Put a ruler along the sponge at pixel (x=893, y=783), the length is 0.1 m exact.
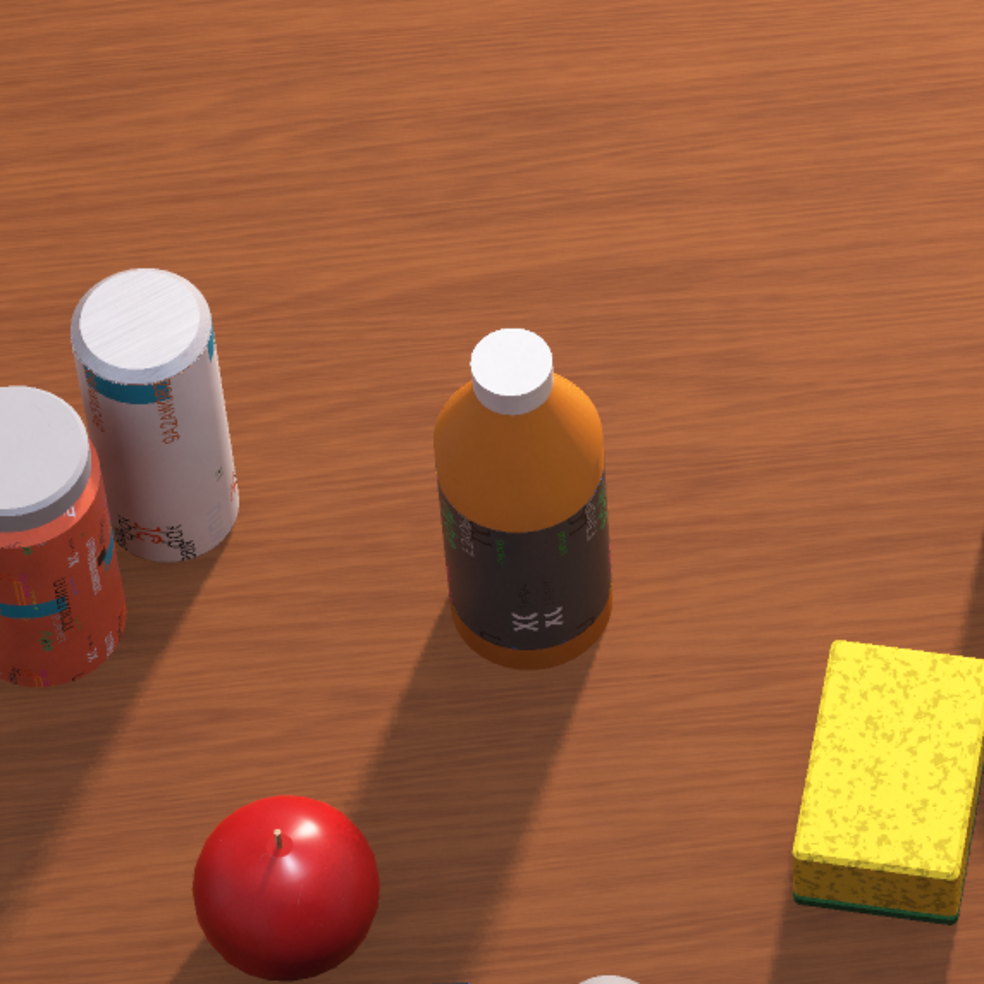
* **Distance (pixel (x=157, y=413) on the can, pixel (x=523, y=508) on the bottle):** 0.14 m.
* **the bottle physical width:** 0.06 m.
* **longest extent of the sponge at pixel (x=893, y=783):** 0.1 m.
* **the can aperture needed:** 0.05 m.
